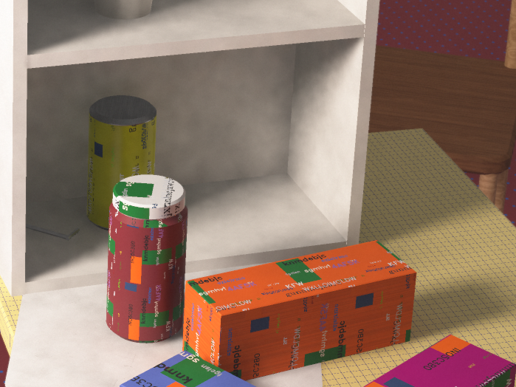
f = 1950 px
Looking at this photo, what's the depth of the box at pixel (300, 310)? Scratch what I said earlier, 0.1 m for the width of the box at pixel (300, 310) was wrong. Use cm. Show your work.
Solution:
True size ≈ 9.5 cm
Edge pixels: (288, 259), (310, 364)
Apparent size = sqrt((310 - 288)^2 + (364 - 259)^2) = 107 px
Depth = focal length * true size / apparent size = 1950 * 9.5 / 107 = 173.1 cm
